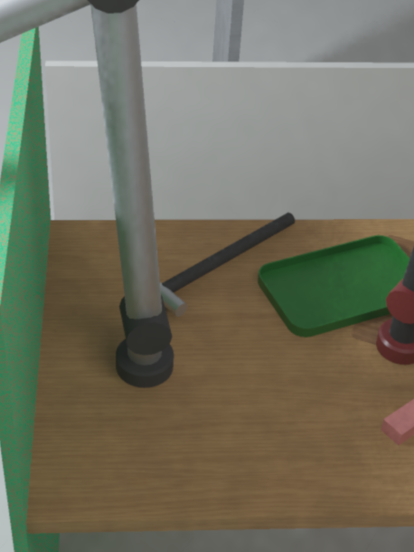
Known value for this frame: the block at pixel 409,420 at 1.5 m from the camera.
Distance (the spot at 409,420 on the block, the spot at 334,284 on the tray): 0.3 m
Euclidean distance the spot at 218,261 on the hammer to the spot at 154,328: 0.3 m
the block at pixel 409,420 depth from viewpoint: 1.5 m
